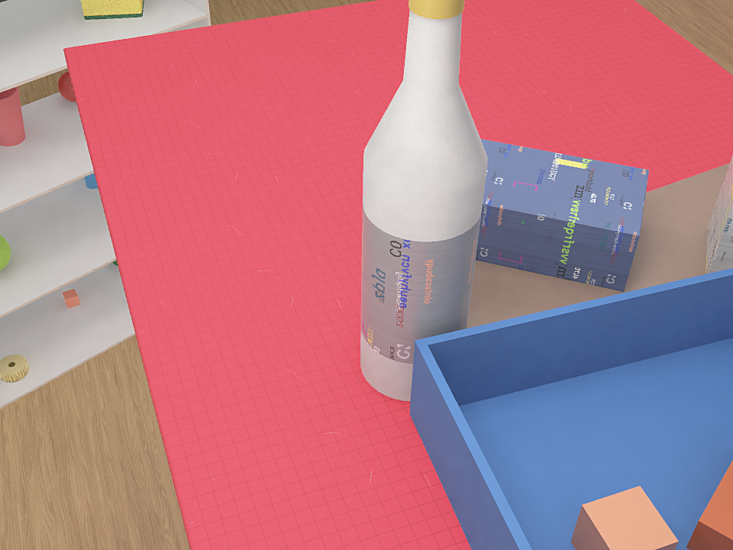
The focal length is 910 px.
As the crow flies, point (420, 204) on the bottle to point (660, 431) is 25 cm.
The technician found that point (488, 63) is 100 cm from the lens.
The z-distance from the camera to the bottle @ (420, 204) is 52.2 cm.
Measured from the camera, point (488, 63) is 100 cm away.
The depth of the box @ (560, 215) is 70.3 cm.
